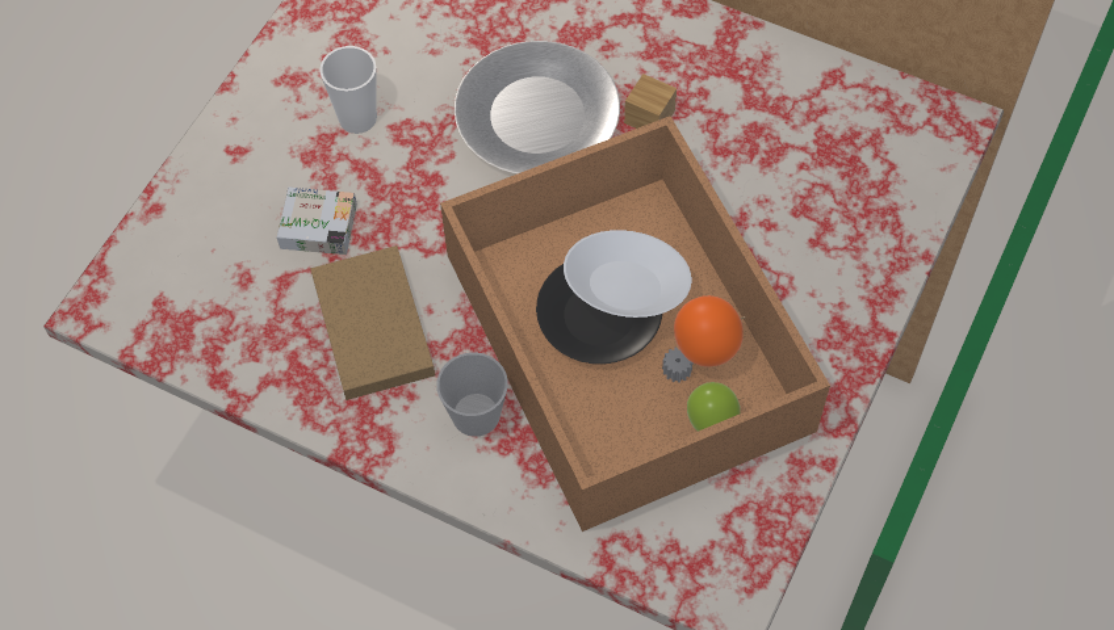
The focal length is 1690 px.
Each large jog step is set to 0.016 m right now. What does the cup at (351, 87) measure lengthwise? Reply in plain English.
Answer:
I'd put the cup at (351, 87) at 0.11 m.
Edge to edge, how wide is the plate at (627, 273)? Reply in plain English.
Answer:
0.15 m wide.
